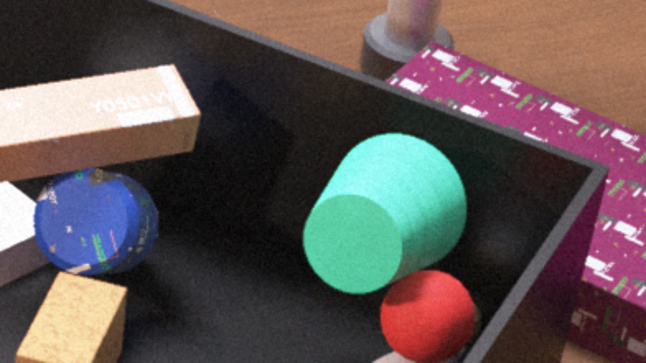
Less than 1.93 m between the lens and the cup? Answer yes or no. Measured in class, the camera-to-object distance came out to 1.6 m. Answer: Yes.
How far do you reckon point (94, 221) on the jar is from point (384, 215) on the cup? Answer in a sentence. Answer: From point (94, 221) on the jar to point (384, 215) on the cup it is 0.23 m.
